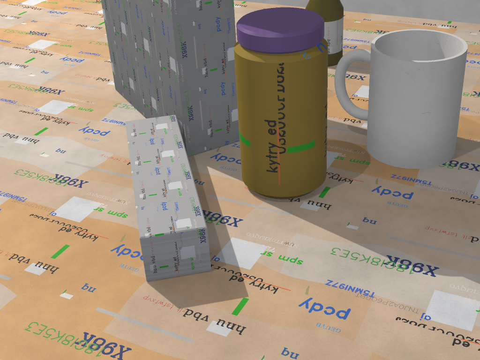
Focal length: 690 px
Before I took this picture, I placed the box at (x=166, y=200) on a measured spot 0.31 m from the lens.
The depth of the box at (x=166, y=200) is 0.31 m.
